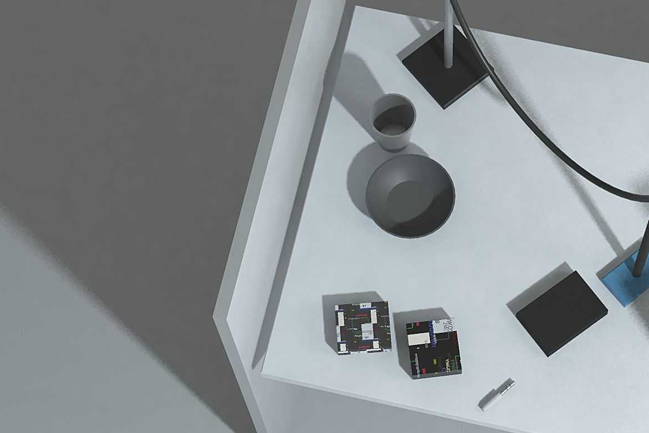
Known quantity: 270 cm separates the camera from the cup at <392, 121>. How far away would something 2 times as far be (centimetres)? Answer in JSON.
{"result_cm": 540}
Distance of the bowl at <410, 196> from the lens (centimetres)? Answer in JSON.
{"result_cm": 267}
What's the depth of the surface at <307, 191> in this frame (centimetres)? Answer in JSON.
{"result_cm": 268}
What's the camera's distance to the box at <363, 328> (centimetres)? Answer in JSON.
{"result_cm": 259}
